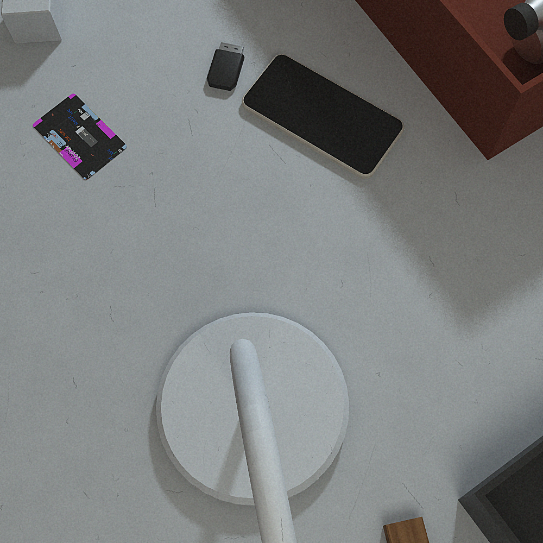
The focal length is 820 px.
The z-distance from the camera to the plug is 830 mm.
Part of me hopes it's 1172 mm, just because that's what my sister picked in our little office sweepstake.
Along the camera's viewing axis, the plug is 830 mm out.
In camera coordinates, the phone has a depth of 811 mm.
